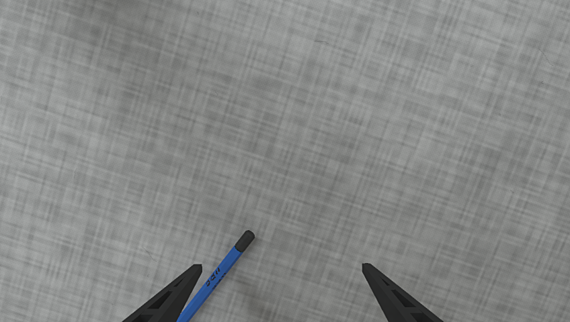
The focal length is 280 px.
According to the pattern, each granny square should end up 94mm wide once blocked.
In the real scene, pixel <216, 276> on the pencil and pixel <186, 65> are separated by 131mm, point to point.
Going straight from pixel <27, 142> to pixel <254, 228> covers 151mm.
